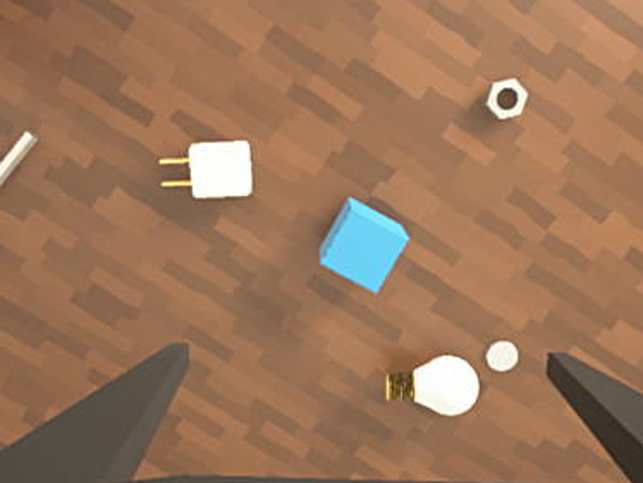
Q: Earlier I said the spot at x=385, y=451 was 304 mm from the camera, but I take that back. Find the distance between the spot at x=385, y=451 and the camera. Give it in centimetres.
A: 37.5
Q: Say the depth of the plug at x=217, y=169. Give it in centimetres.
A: 31.5
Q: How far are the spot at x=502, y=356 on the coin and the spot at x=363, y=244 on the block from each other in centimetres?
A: 12.3
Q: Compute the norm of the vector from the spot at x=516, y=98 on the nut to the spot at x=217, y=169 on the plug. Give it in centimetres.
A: 16.9
